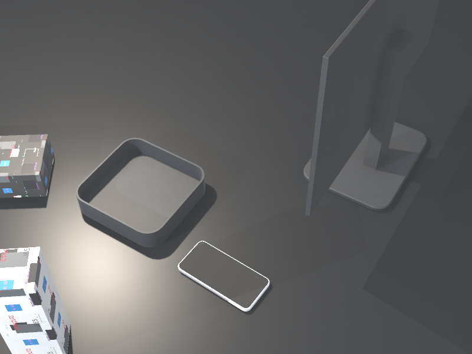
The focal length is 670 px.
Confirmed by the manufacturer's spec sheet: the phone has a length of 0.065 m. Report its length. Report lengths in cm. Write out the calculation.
Real span ≈ 6.5 cm (your figure)
No estimate is needed, so the answer is 6.5 cm.
